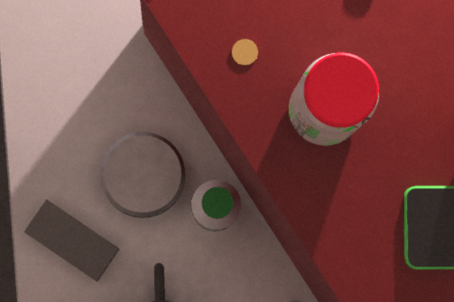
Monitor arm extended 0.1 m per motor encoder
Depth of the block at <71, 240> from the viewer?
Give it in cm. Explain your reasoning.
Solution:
True size ≈ 8.8 cm
Endpoints: (35, 216), (108, 265)
Size in the image = √((108 − 35)² + (265 − 216)²) = 88 px
Focal length ≈ 1560 px
Depth = focal length × true size / size in the image = 1560 × 8.8 / 88 = 156.0 cm
